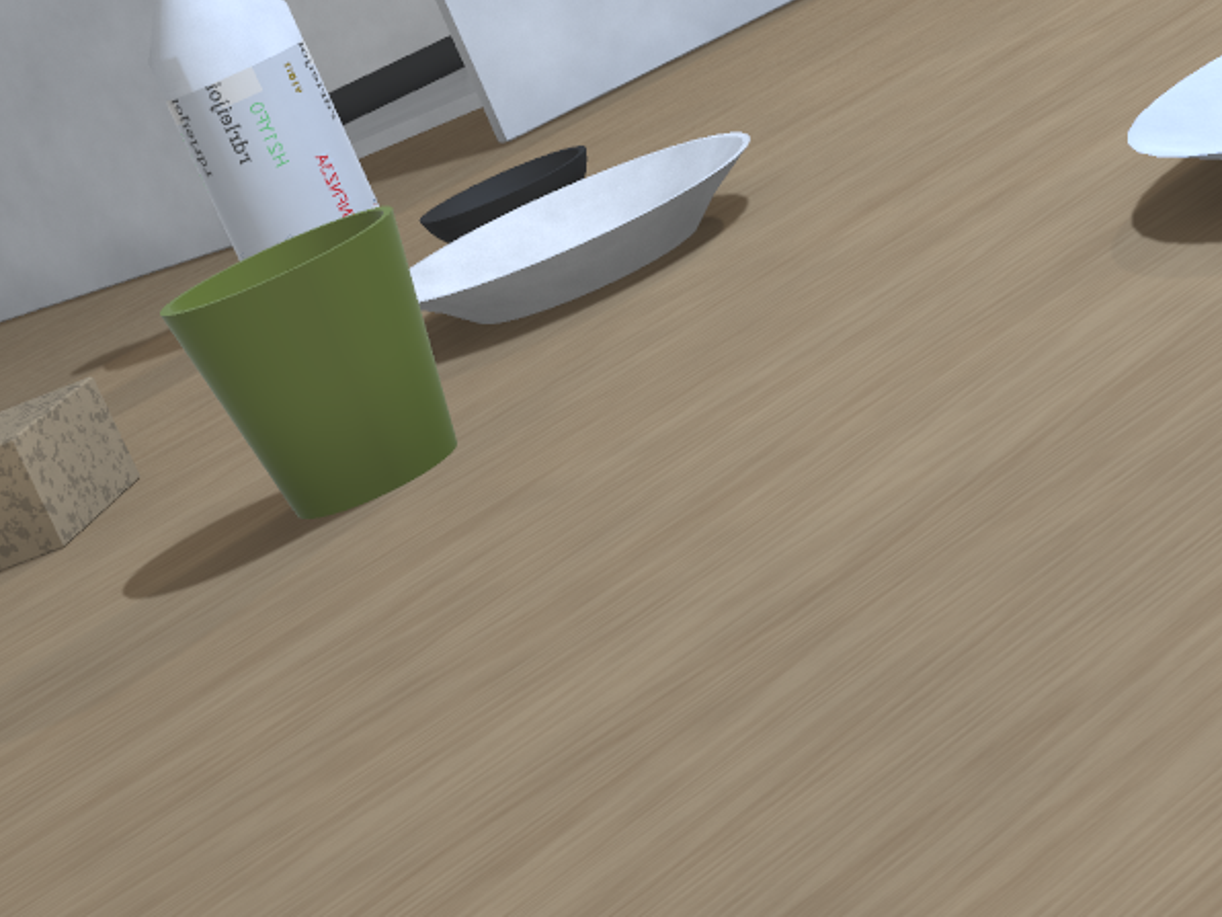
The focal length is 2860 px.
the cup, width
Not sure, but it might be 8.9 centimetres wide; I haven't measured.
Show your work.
Distance from the camera ≈ 87.3 cm
Edges: (231, 414), (425, 326)
Size in pixels = sqrt((425 - 231)^2 + (414 - 326)^2) = 213 px
Real size = distance from the camera * size in pixels / focal length = 87.3 * 213 / 2860 = 6.5 cm
